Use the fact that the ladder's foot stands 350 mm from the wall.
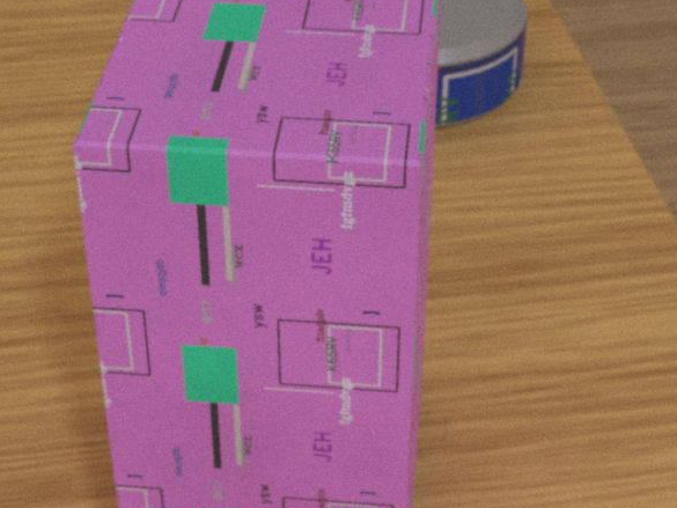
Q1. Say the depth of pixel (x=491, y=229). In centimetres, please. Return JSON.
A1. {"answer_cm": 52.9}

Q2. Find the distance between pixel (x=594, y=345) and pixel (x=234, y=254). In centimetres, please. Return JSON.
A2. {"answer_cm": 21.1}

